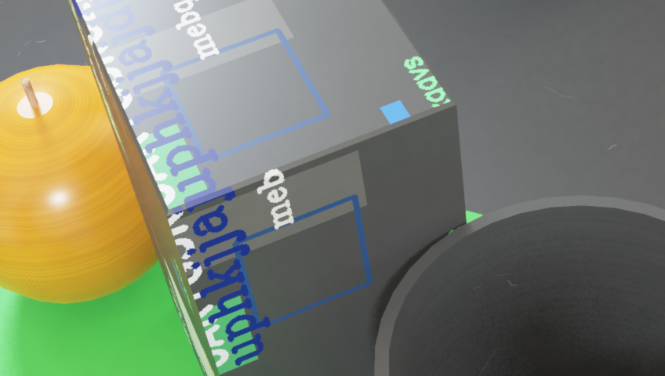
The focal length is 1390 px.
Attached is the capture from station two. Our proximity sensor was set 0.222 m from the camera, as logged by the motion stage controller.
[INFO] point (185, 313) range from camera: 0.377 m
